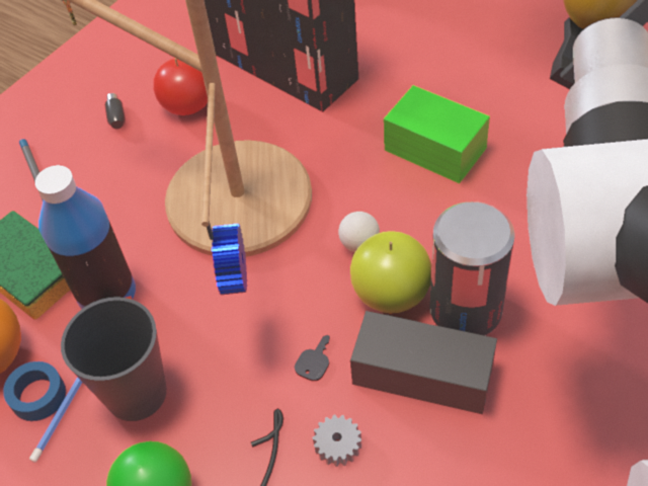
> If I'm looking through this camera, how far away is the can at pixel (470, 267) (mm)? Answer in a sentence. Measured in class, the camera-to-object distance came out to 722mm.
It's 722mm.
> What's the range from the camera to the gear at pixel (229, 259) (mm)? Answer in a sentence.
It's 702mm away.
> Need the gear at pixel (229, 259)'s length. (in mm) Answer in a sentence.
It's 55mm long.
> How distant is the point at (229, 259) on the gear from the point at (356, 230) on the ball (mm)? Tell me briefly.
184mm
